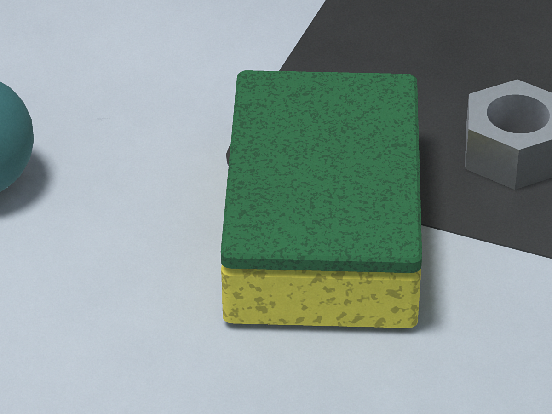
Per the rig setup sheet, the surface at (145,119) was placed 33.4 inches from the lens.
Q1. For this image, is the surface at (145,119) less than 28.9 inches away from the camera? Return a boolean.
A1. False

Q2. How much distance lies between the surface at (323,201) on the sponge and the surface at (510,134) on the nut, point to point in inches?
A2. Roughly 4.1 inches

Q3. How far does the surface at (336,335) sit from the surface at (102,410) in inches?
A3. Roughly 3.9 inches

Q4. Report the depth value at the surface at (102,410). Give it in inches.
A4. Roughly 28.1 inches

